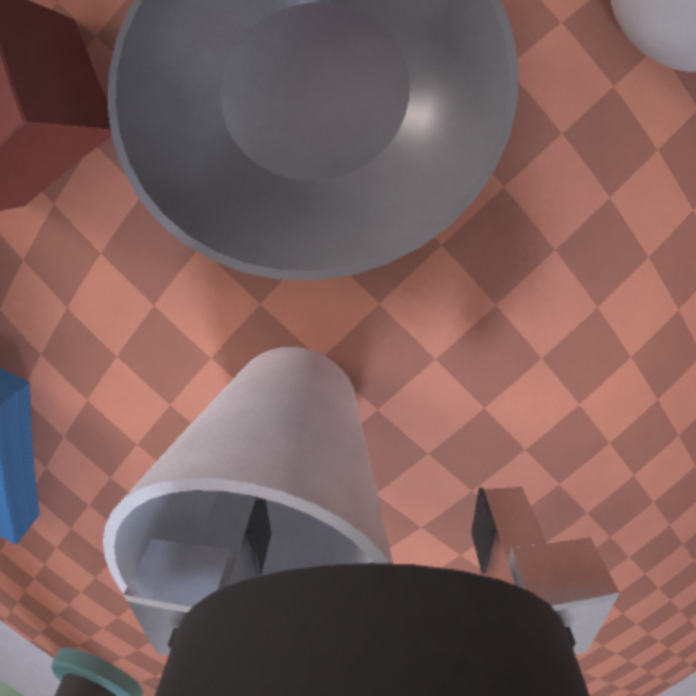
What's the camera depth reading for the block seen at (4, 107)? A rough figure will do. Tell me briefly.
9 centimeters, roughly.
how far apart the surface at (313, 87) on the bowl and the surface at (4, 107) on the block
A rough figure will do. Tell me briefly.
Estimated: 10 centimeters.
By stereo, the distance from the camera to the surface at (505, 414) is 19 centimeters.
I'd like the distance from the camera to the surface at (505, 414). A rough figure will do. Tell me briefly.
The camera is 19 centimeters from the surface at (505, 414).
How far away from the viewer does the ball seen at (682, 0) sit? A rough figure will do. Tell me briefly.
The camera is 8 centimeters from the ball seen at (682, 0).
